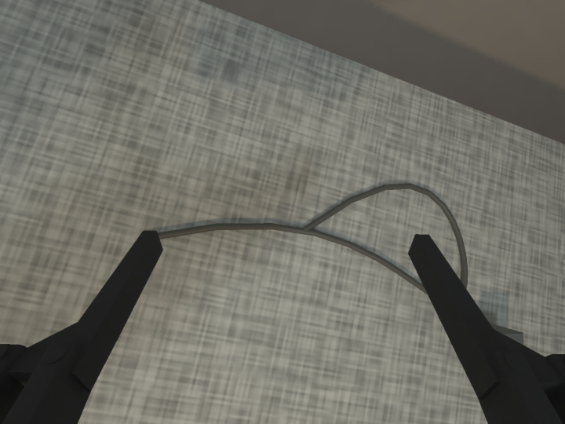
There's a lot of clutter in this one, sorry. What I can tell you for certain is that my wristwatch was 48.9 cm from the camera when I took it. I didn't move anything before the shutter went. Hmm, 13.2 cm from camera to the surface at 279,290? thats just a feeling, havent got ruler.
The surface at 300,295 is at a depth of 23.6 cm.
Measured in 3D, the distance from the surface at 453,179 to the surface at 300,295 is 19.4 cm.
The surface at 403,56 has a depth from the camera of 68.6 cm.
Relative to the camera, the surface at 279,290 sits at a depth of 23.2 cm.
